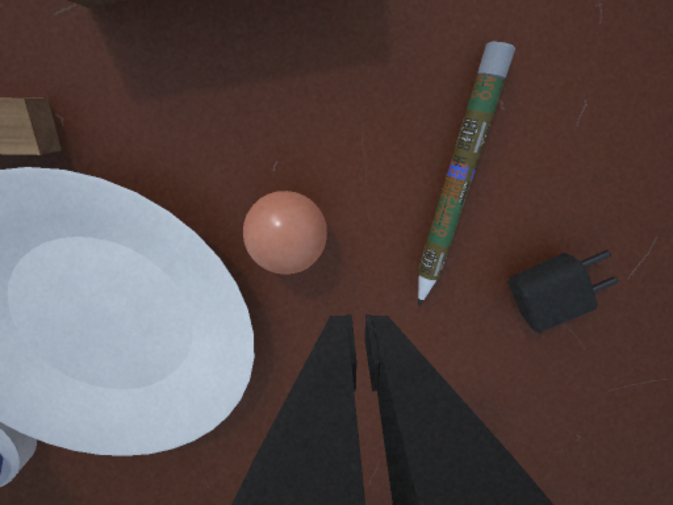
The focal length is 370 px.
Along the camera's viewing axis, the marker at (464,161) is 0.187 metres out.
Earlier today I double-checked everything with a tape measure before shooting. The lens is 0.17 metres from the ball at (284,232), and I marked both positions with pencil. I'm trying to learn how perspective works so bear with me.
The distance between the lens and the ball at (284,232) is 0.17 metres.
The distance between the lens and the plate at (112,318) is 0.231 metres.
